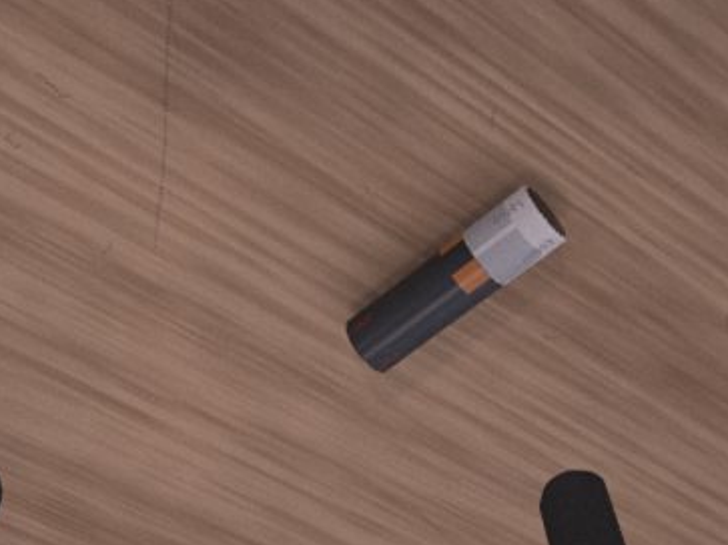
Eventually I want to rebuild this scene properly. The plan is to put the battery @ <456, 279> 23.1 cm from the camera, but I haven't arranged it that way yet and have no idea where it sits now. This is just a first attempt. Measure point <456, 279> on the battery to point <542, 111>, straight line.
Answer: 3.8 cm
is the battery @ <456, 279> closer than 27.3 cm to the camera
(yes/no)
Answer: yes
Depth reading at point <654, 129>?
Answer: 21.4 cm
